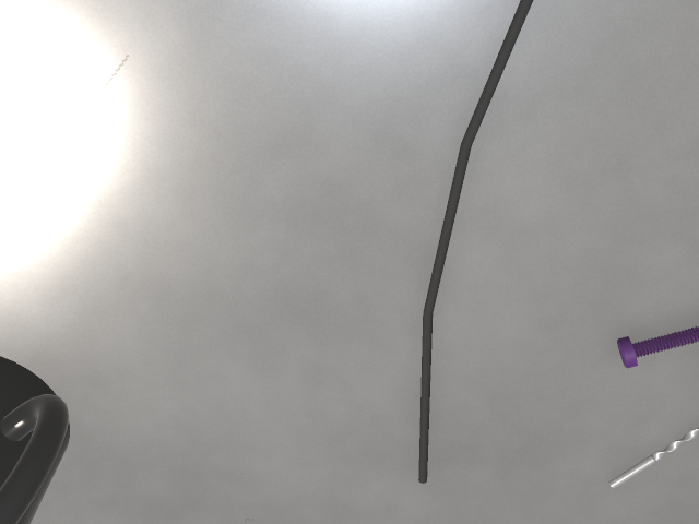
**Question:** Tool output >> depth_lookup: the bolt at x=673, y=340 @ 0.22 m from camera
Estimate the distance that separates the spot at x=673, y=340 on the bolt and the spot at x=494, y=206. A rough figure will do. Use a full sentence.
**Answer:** The spot at x=673, y=340 on the bolt and the spot at x=494, y=206 are 0.07 m apart.

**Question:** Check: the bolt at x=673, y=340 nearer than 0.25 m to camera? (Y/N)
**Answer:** Y

